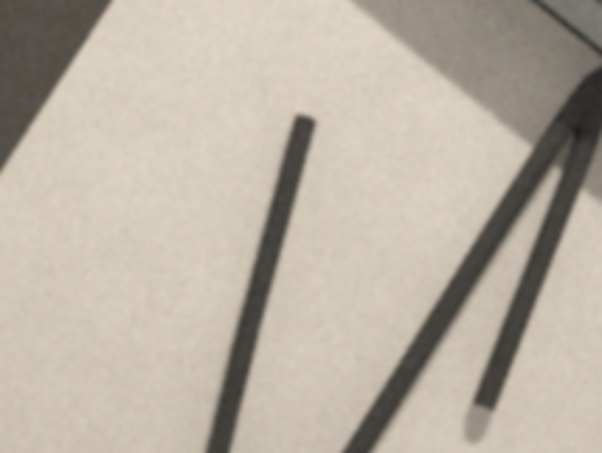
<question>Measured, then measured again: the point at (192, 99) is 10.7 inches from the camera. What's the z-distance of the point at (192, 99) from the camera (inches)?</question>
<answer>10.7 inches</answer>
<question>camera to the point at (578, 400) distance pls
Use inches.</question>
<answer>10.4 inches</answer>
